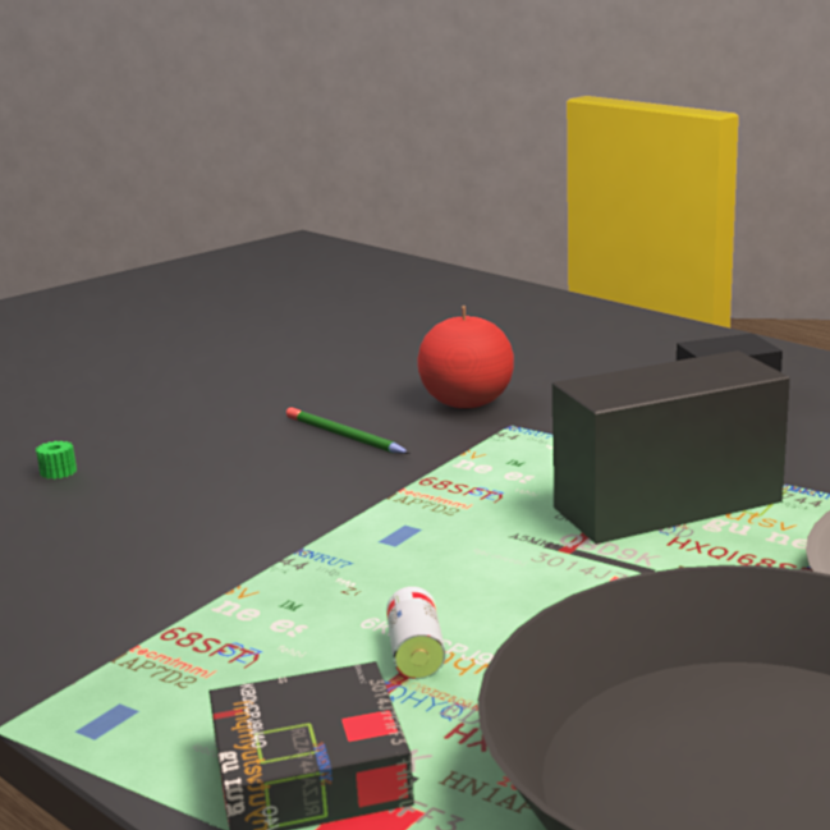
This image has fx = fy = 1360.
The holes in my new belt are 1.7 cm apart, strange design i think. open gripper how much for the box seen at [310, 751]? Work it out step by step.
Depth ≈ 57.5 cm
Opposite edges: (219, 766), (403, 734)
Size in the image = √((403 − 219)² + (766 − 734)²) = 187 px
True size = depth × size in the image ÷ focal length = 57.5 × 187 ÷ 1360 = 7.9 cm
